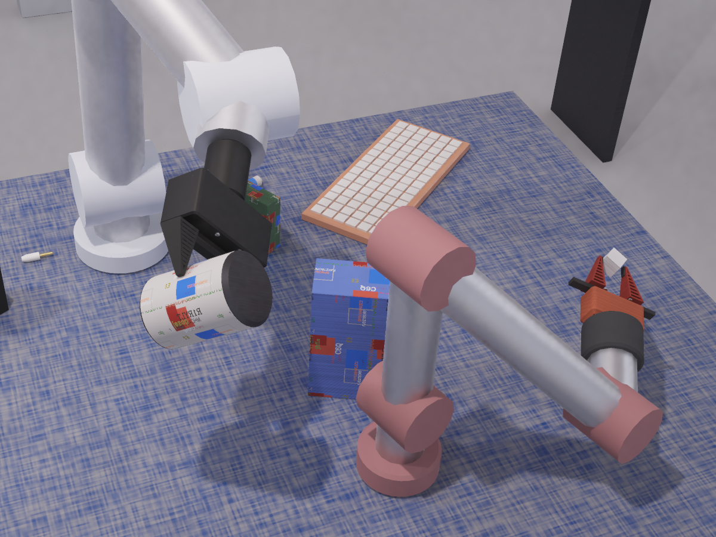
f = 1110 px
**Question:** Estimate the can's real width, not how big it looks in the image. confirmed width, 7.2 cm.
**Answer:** 7.2 cm, as you mentioned.

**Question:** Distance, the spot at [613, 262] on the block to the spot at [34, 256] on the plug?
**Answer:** I get 76.4 cm.

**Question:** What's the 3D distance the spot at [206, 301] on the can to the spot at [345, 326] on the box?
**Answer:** I get 27.7 cm.

